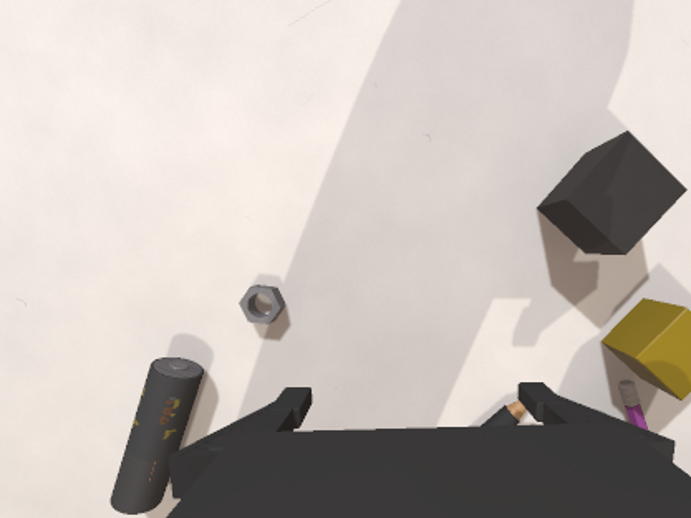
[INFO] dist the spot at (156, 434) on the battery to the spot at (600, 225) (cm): 20.2
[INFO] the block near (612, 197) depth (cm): 12.2
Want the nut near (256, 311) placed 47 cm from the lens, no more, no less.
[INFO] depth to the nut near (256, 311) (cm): 17.6
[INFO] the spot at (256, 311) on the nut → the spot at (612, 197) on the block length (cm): 15.4
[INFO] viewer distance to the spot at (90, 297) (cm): 19.3
